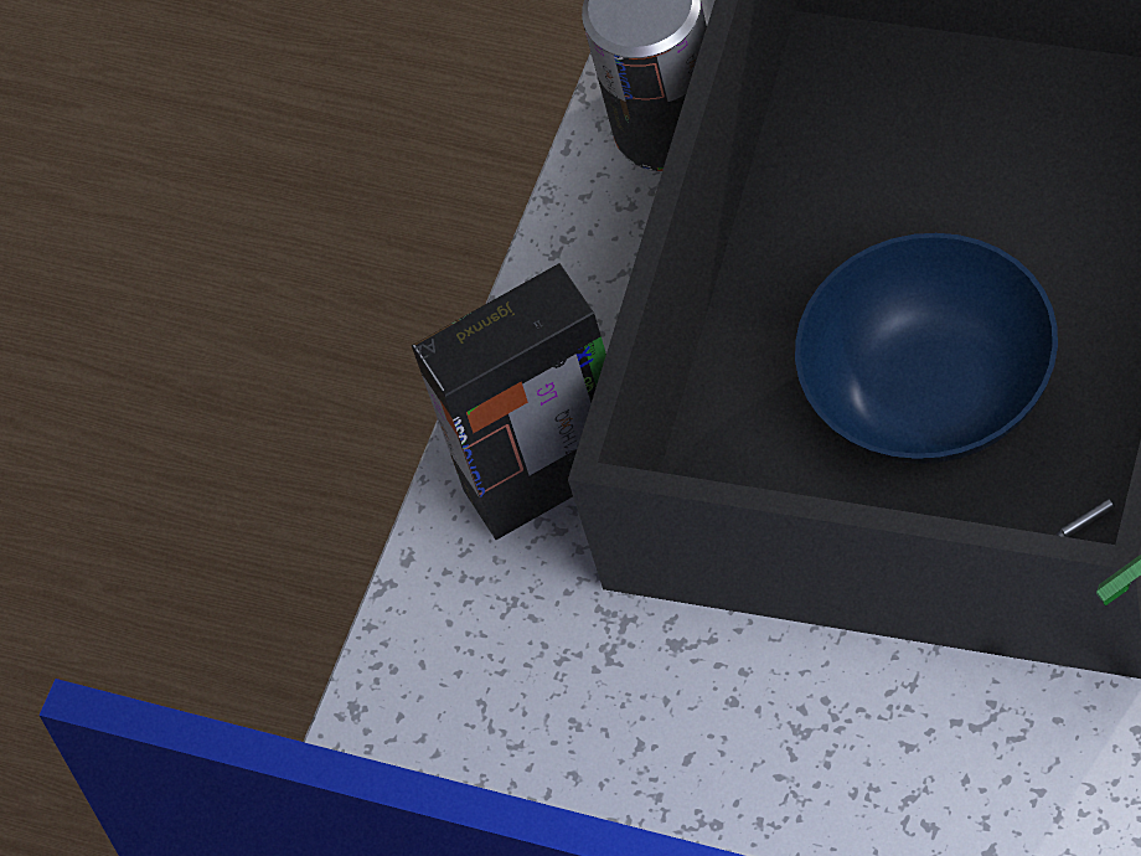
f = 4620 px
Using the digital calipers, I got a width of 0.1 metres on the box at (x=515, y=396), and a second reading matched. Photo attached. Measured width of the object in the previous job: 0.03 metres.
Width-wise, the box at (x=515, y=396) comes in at 0.1 metres.
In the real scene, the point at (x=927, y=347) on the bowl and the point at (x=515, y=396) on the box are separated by 0.3 metres, point to point.
